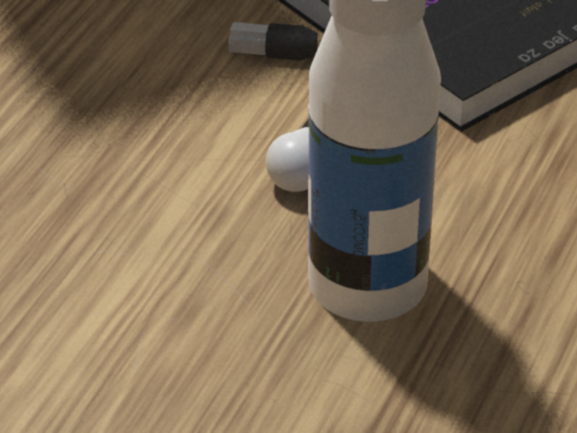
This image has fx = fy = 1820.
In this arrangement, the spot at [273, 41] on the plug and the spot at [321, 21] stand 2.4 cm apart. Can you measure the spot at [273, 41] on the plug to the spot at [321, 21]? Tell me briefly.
The answer is 2.4 cm.
